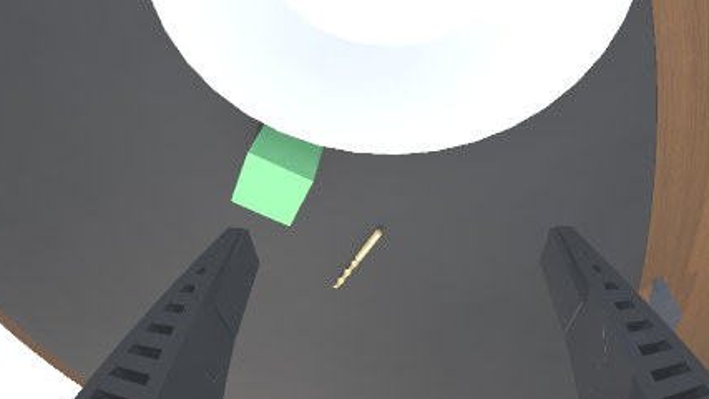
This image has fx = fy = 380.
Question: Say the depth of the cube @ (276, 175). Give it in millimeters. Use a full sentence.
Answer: In camera coordinates, the cube @ (276, 175) has a depth of 146mm.

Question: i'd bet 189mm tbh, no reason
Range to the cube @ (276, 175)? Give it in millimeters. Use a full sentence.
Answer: The z-distance from the camera to the cube @ (276, 175) is 146mm.

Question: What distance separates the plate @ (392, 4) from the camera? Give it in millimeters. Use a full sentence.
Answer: The depth of the plate @ (392, 4) is 123mm.

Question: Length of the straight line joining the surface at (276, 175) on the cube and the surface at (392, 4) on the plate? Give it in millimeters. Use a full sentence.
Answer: Going straight from the surface at (276, 175) on the cube to the surface at (392, 4) on the plate covers 77mm.

